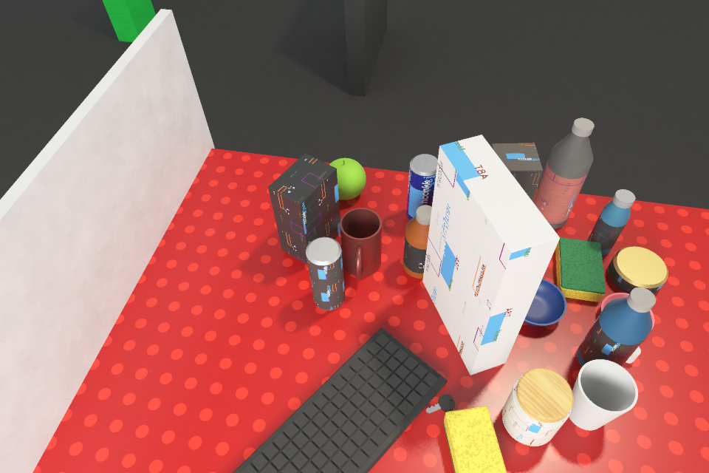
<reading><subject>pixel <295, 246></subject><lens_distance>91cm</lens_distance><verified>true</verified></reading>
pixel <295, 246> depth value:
91cm
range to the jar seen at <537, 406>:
66cm
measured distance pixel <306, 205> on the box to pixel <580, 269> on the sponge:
46cm
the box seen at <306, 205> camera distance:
82cm
